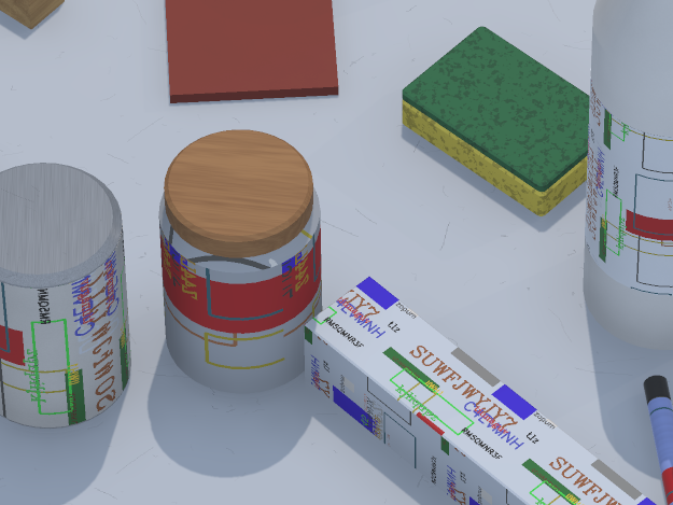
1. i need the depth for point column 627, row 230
Roughly 2.46 meters
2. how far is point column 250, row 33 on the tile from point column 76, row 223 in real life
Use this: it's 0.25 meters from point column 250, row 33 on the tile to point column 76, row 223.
0.25 meters
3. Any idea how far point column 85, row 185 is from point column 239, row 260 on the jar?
Roughly 0.08 meters
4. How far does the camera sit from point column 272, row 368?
Roughly 2.53 meters
